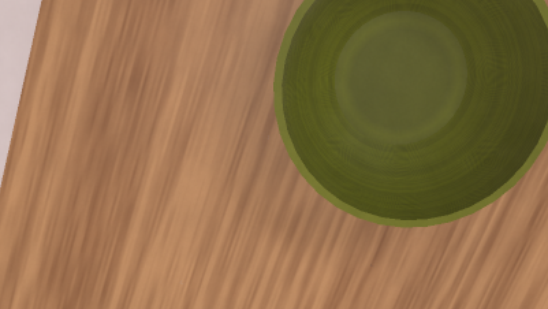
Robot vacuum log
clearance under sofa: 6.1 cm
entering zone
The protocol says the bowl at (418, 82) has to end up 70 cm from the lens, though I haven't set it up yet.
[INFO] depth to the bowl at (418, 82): 25.4 cm
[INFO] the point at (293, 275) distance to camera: 28 cm
